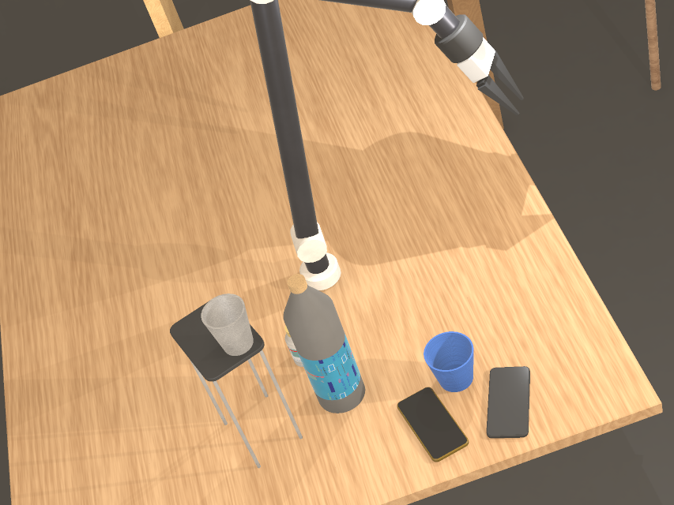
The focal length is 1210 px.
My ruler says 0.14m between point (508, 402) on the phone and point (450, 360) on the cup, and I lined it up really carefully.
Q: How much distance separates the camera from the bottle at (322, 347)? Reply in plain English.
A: It's 2.04m away.
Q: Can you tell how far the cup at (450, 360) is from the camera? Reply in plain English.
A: The camera is 2.17m from the cup at (450, 360).
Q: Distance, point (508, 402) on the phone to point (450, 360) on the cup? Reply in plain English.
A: I'll go with the given 0.14m.
